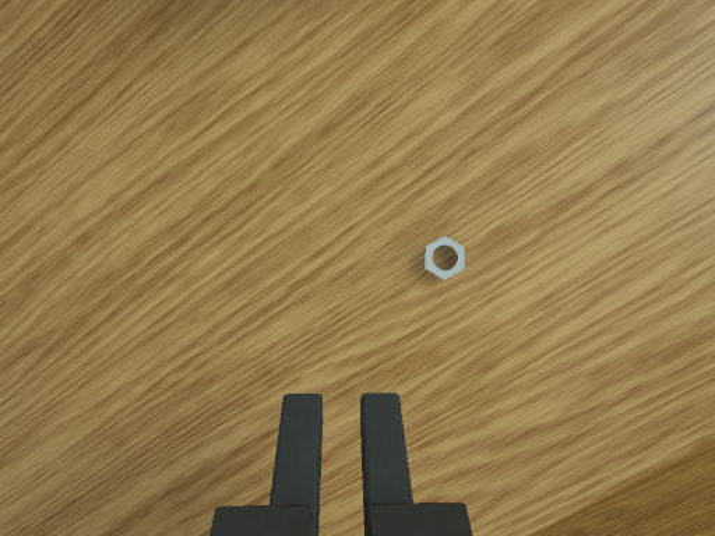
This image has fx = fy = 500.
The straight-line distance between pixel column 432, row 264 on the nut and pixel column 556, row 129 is 76 millimeters.
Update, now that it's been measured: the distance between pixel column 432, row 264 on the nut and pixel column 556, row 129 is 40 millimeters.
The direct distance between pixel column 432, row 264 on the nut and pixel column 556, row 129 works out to 40 millimeters.
